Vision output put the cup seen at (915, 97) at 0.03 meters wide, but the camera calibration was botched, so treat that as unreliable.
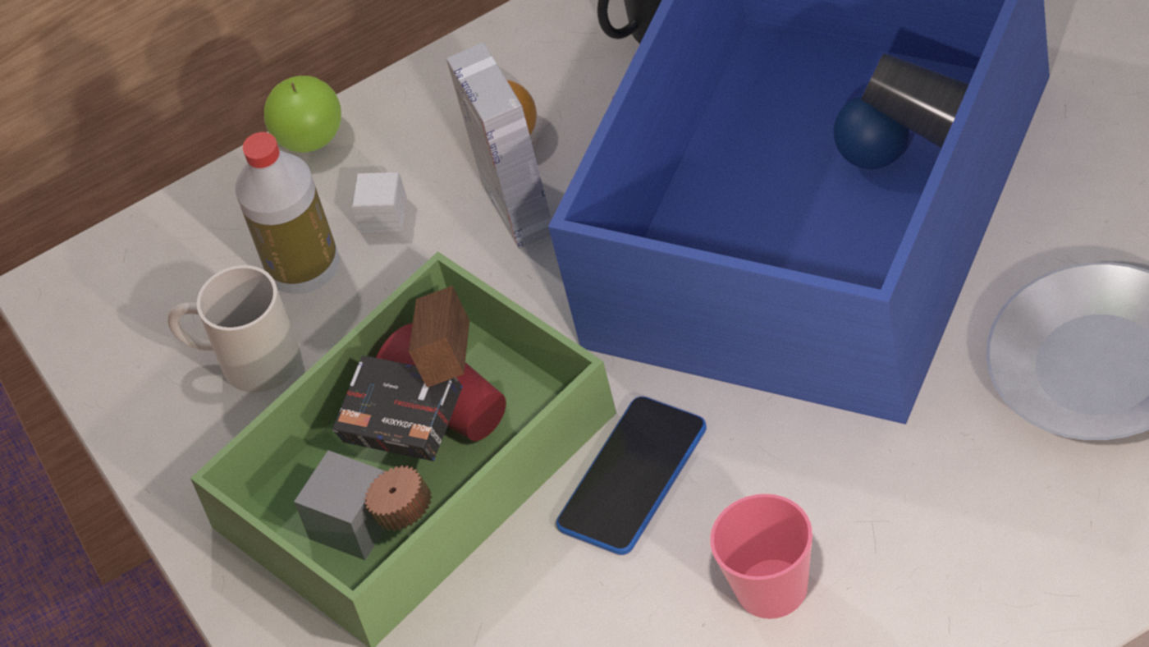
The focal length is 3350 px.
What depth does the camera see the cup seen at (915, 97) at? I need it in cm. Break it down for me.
Physical span: about 5.2 cm
Endpoints: (901, 123), (925, 68)
Apparent span = sqrt((925 - 901)^2 + (123 - 68)^2) = 60 px
Distance = focal length * physical span / apparent span = 3350 * 5.2 / 60 = 290.3 cm
